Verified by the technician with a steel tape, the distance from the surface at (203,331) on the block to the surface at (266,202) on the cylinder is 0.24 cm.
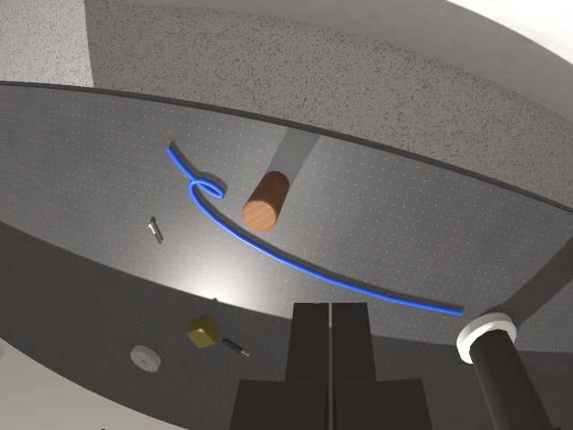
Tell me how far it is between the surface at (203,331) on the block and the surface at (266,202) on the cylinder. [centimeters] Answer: About 23.2 cm, going by the photo. Is 0.24 cm a typo?
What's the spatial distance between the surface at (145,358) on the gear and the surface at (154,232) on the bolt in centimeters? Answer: Roughly 25.2 cm.
